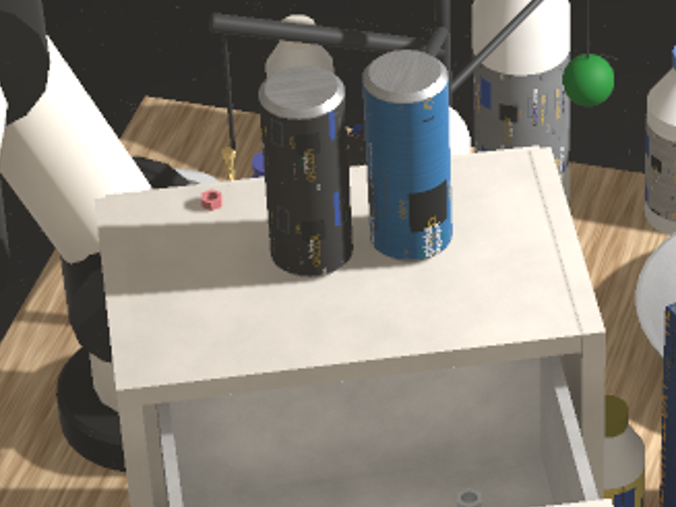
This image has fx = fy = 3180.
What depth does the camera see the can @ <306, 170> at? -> 196 cm
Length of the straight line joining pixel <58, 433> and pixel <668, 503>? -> 47 cm
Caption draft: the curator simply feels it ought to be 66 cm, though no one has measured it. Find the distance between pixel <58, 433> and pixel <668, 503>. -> 47 cm
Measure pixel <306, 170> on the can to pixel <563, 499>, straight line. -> 27 cm
